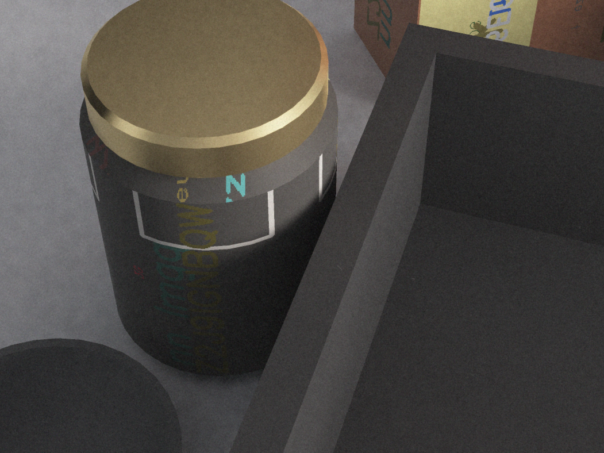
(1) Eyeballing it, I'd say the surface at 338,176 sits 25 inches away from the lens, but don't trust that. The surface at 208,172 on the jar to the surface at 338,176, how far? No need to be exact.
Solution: Roughly 5 inches.
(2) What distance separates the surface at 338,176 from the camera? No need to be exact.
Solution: I'd say 17 inches.
